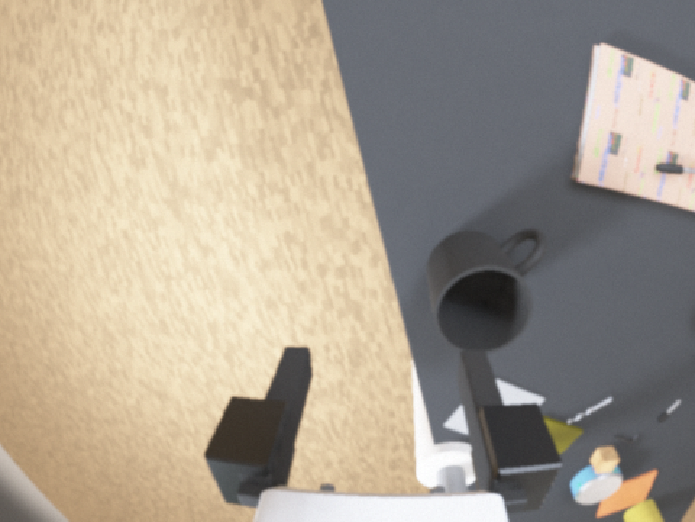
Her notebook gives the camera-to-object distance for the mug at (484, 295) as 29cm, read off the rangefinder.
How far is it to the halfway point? 14.5cm.
